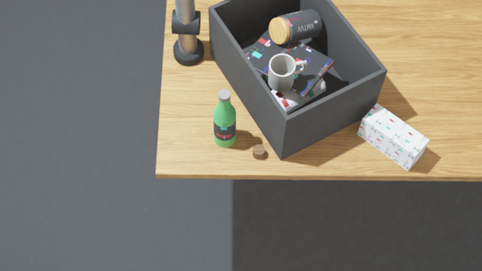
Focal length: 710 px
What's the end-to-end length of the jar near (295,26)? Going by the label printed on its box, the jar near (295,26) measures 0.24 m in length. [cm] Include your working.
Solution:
Actual size ≈ 24.0 cm (as stated)
Answer: 24.0 cm
